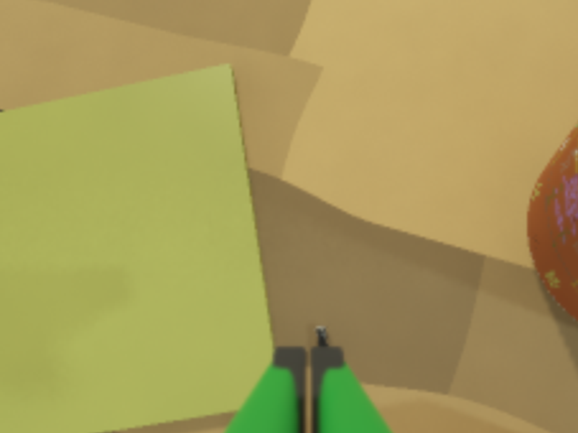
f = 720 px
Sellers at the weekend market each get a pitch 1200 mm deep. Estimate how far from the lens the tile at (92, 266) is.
Roughly 231 mm from the viewpoint.
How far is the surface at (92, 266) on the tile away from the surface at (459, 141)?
Roughly 123 mm in a straight line.
